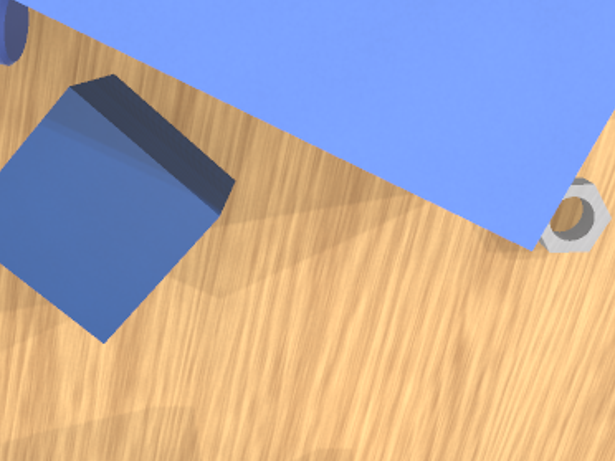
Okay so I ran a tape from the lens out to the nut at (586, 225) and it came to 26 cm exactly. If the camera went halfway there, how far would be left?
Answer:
13 cm
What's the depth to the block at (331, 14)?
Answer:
17.4 cm
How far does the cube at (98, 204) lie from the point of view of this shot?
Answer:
21.5 cm
